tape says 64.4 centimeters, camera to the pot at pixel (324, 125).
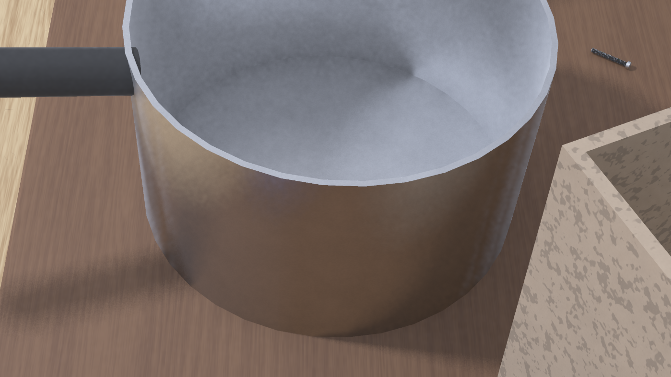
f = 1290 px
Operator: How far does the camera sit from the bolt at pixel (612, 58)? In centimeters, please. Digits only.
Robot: 68.9
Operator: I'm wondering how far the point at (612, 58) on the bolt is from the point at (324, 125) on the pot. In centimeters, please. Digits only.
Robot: 16.4
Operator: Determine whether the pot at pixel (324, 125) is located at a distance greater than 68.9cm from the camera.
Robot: No
